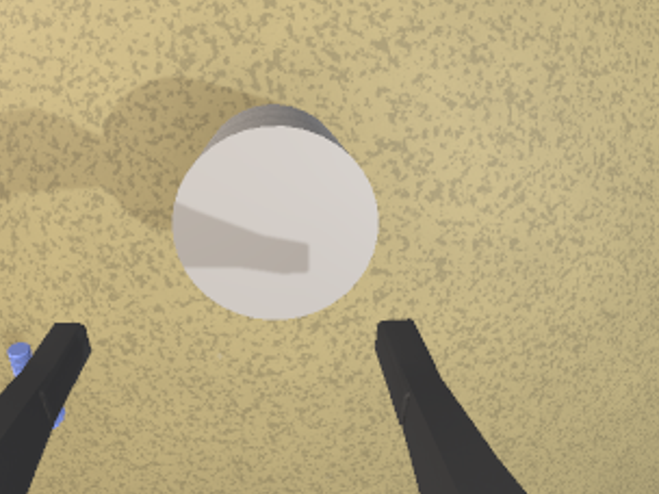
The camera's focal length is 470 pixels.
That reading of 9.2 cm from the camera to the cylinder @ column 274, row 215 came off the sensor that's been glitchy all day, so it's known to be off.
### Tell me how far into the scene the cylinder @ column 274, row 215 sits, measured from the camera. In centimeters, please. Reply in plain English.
The z-distance from the camera to the cylinder @ column 274, row 215 is 11.9 cm.

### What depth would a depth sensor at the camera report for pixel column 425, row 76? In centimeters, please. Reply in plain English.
Pixel column 425, row 76 is at a depth of 16.7 cm.

